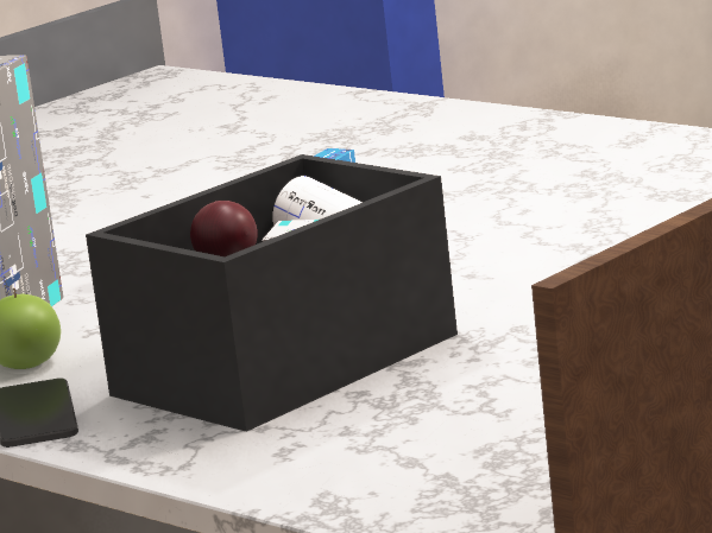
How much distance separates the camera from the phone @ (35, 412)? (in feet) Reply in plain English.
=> Approximately 8.6 feet.
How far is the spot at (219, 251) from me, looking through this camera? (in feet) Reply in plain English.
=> It's roughly 8.6 feet from the lens.
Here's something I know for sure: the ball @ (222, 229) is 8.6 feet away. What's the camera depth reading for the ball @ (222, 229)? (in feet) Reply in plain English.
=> 8.6 feet, going by the figure you gave.
